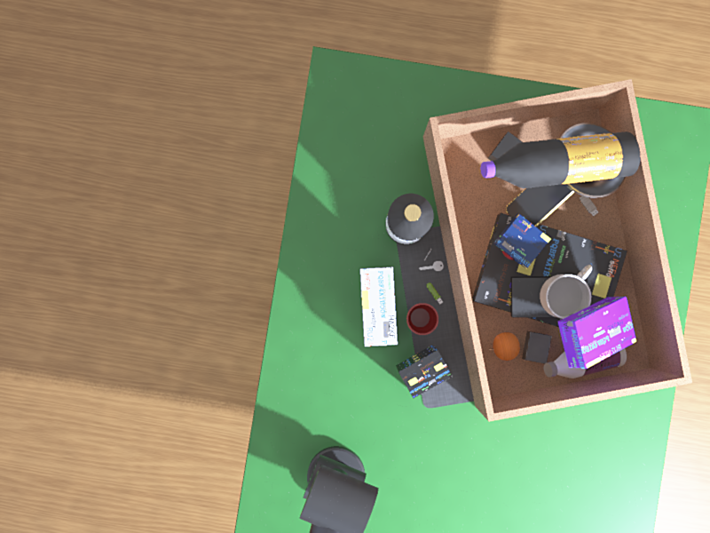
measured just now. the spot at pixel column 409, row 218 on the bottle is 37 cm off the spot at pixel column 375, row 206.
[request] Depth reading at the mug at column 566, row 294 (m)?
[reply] 2.17
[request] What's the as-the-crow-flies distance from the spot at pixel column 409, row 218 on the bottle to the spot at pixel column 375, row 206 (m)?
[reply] 0.37
